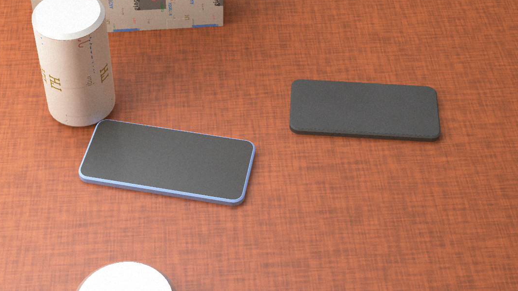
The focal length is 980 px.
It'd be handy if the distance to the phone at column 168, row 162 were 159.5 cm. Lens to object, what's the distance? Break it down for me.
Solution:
Real span ~ 15.5 cm
Endpoints: (87, 148), (249, 174)
Span in pixels = sqrt((249 - 87)**2 + (174 - 148)**2) = 164 px
Depth = focal length * real span / span in pixels = 980 * 15.5 / 164 = 92.6 cm
